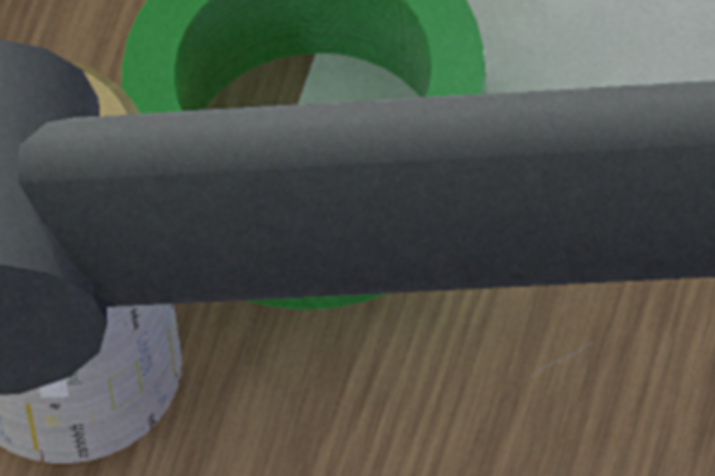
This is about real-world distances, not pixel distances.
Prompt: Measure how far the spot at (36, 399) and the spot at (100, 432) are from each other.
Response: 0.03 m

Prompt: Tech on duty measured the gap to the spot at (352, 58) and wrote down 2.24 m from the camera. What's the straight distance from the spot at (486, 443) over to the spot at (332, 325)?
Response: 0.06 m

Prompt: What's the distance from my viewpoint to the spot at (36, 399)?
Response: 2.13 m

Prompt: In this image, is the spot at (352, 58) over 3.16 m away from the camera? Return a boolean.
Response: false

